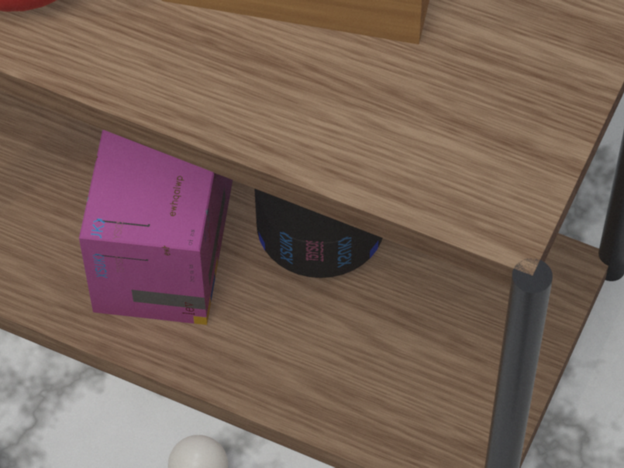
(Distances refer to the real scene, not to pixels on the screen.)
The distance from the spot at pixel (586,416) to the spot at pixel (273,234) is 0.186 meters.
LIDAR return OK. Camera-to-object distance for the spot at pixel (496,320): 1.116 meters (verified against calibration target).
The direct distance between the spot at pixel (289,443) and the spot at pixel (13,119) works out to 0.247 meters.
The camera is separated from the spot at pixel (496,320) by 1.116 meters.
